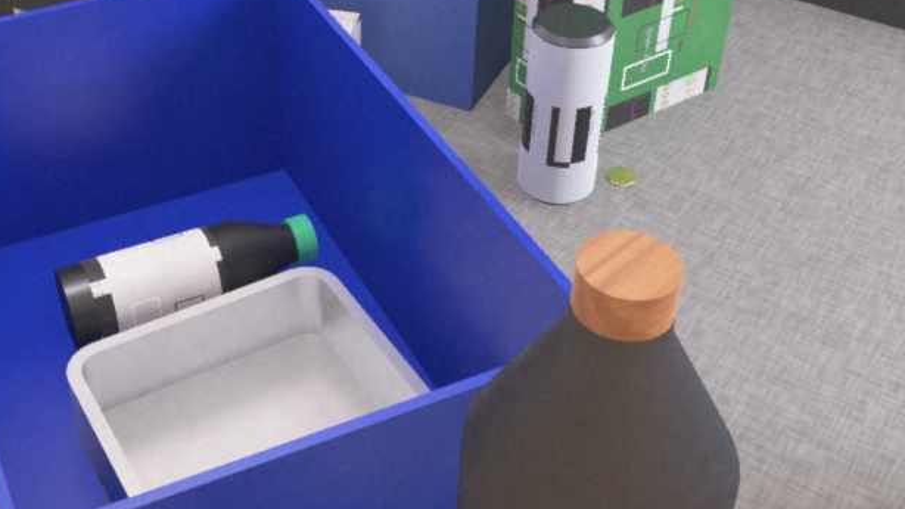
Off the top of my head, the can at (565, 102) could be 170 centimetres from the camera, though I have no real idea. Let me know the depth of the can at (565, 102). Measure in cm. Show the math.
Real span ≈ 5.0 cm
Edges: (525, 100), (603, 107)
Span in the image = √((603 - 525)² + (107 - 100)²) = 78 px
Focal length ≈ 1270 px
Depth = focal length · real span / span in the image = 1270 · 5.0 / 78 = 81.4 cm
